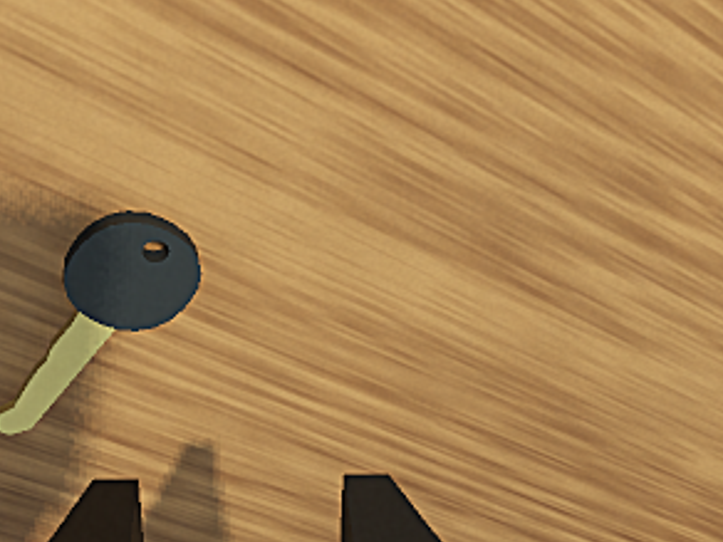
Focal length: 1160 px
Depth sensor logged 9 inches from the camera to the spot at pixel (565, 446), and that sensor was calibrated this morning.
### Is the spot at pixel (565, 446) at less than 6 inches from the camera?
No.

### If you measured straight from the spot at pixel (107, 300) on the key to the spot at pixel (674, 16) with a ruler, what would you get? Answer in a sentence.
The Euclidean distance from the spot at pixel (107, 300) on the key to the spot at pixel (674, 16) measures 4 inches.

